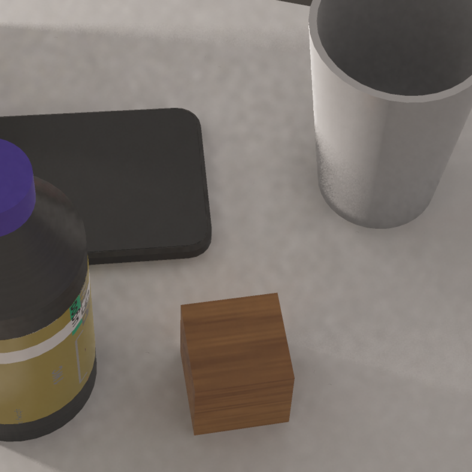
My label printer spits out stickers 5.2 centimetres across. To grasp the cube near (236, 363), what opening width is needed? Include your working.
Distance from the camera ≈ 60.9 cm
Edge pixels: (183, 370), (289, 355)
Apparent span = √((289 - 183)² + (370 - 355)²) = 107 px
Focal length ≈ 1660 px
Actual span = distance from the camera × apparent span / focal length = 60.9 × 107 / 1660 = 3.9 cm
